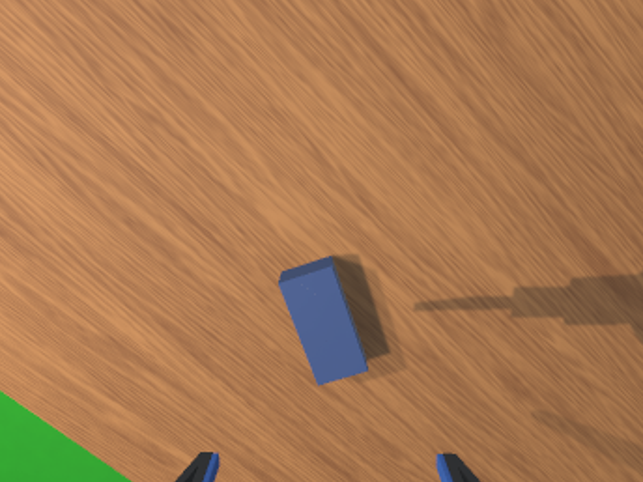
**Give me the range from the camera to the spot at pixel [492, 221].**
The spot at pixel [492, 221] has a depth from the camera of 278 mm.

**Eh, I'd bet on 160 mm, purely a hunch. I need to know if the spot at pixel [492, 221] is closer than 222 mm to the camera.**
no

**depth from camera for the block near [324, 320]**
The block near [324, 320] is at a depth of 267 mm.

